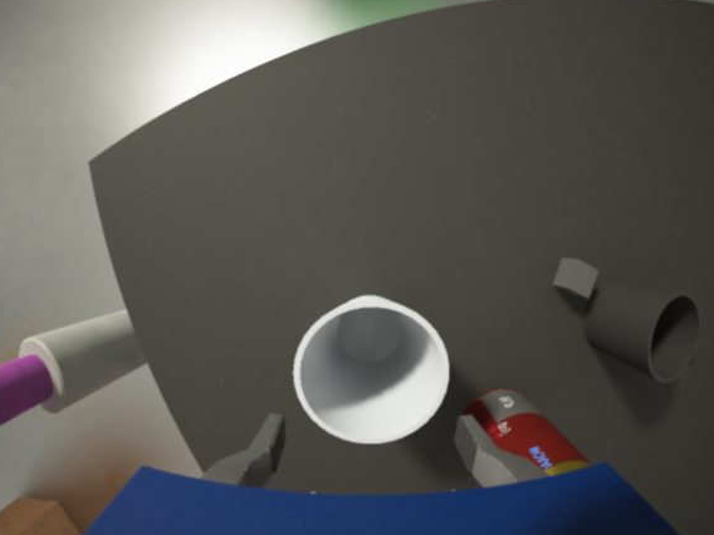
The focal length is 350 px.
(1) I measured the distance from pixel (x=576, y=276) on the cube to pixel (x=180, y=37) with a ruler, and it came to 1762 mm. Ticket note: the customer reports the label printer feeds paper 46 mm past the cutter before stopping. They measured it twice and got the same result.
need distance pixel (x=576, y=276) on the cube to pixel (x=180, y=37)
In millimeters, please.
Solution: 1762
